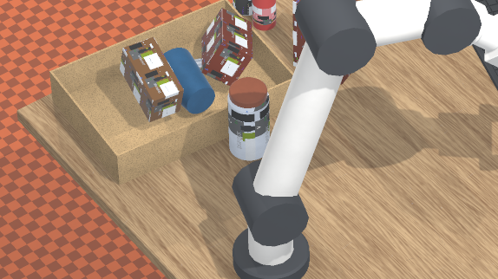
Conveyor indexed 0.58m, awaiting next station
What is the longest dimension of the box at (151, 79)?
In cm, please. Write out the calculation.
Depth ≈ 454.3 cm
Edge pixels: (132, 44), (170, 113)
Size in pixels = √((170 − 132)² + (113 − 44)²) = 79 px
Focal length ≈ 2480 px
Actual size = depth × size in pixels ÷ focal length = 454.3 × 79 ÷ 2480 = 14.5 cm
